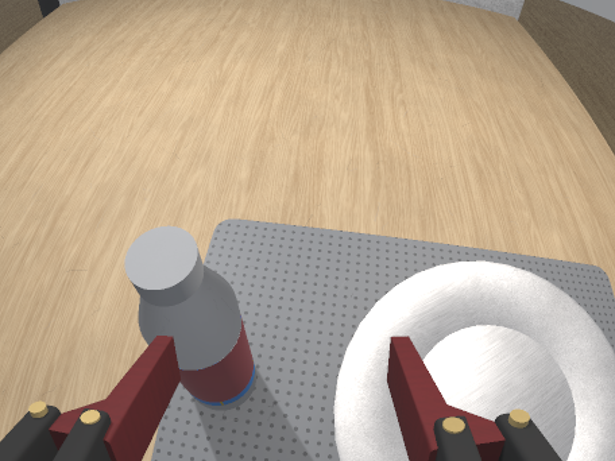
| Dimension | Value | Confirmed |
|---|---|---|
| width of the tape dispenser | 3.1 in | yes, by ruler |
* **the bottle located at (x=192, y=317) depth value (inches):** 6.2
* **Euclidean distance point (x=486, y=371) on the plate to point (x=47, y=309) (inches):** 14.3
